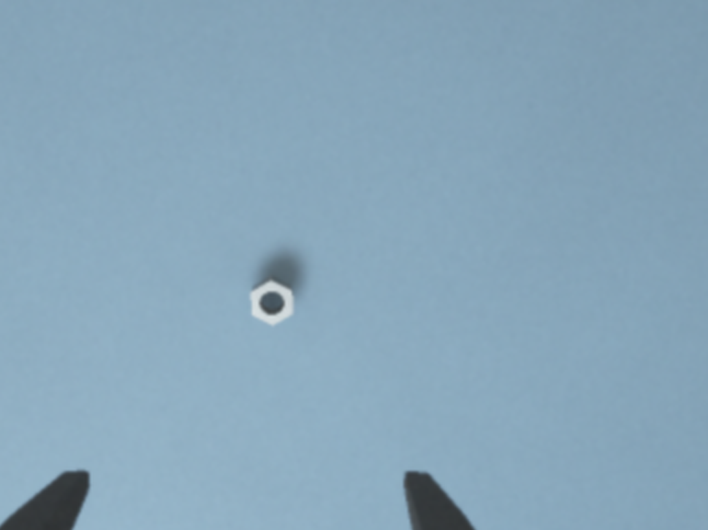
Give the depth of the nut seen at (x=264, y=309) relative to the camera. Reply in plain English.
In camera coordinates, the nut seen at (x=264, y=309) has a depth of 242 mm.

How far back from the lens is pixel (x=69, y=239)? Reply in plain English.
The distance from the camera to pixel (x=69, y=239) is 235 mm.

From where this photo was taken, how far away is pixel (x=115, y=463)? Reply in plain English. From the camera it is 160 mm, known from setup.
The distance from the camera to pixel (x=115, y=463) is 160 mm.

